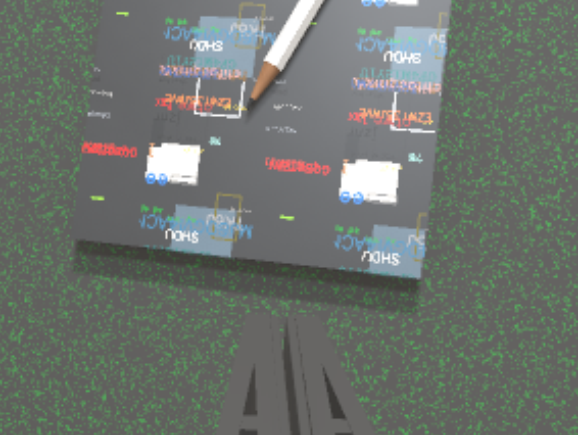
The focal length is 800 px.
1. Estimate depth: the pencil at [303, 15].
36.4 cm
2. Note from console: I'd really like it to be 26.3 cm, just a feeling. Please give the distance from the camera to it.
36.4 cm
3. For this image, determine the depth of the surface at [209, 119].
37.2 cm
